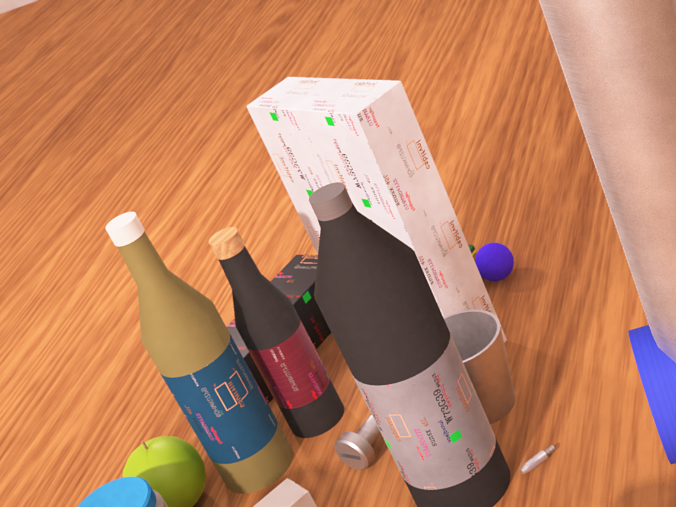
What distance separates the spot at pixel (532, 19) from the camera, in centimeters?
194.8 cm
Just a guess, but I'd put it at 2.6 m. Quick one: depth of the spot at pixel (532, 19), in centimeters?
194.8 cm
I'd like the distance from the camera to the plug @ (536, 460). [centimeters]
101.3 cm
